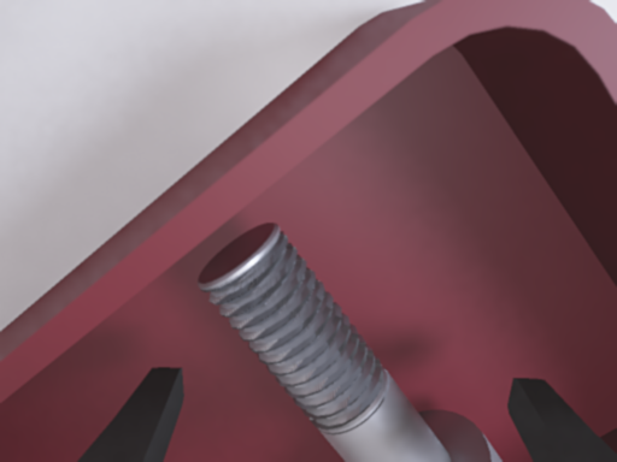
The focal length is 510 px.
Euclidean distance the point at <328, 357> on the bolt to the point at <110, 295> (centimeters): 5
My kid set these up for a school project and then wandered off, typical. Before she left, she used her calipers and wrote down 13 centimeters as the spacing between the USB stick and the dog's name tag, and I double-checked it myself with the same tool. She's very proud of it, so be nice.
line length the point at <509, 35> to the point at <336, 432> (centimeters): 8
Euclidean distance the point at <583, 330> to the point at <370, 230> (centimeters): 6
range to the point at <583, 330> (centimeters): 13
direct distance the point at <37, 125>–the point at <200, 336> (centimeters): 6
